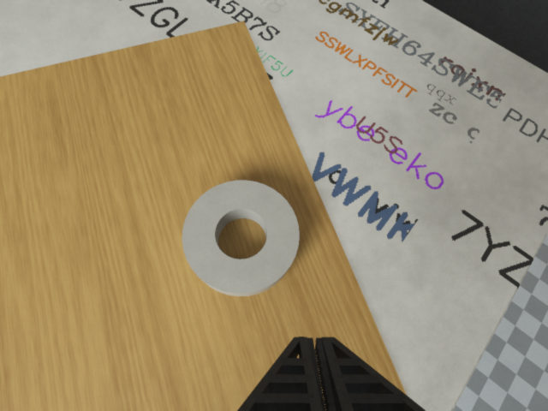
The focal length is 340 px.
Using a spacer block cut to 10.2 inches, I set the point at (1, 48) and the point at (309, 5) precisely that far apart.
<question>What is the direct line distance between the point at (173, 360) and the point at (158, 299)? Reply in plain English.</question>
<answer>I get 1.5 inches.</answer>
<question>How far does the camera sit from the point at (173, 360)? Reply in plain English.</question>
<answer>7.9 inches from the camera.</answer>
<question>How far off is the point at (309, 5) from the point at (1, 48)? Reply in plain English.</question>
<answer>Using the given value, 10.2 inches.</answer>
